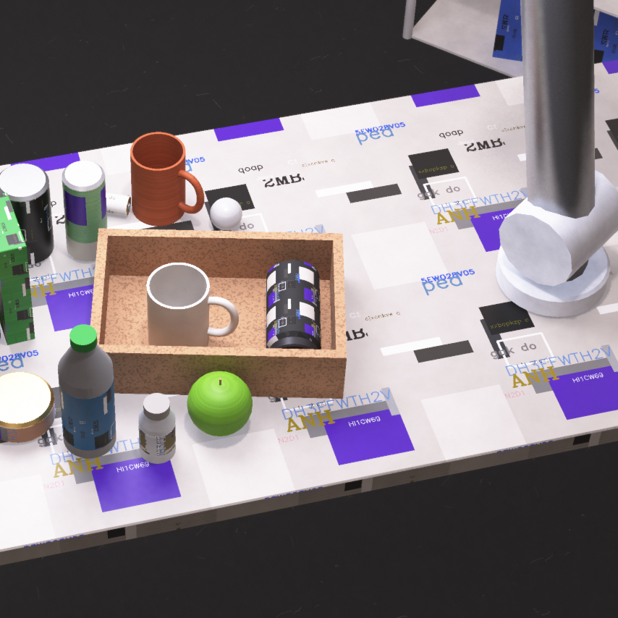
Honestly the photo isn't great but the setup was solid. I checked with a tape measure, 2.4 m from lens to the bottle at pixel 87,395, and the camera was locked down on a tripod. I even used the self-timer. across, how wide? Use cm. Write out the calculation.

Depth = 240.0 cm (given)
Edges: (59, 393), (113, 389)
Span in pixels = √((113 − 59)² + (393 − 389)²) = 54 px
Focal length ≈ 1910 px
True span = depth × span in pixels / focal length = 240.0 × 54 / 1910 = 6.8 cm
